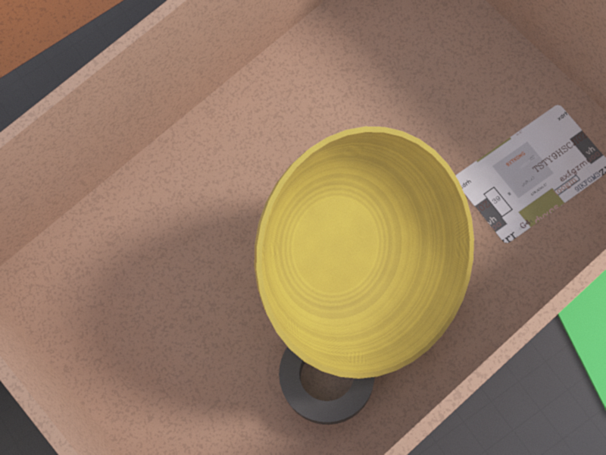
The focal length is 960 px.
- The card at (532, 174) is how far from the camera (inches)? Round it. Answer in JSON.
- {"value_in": 24}
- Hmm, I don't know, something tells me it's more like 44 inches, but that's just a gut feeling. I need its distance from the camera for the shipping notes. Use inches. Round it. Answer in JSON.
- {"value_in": 24}
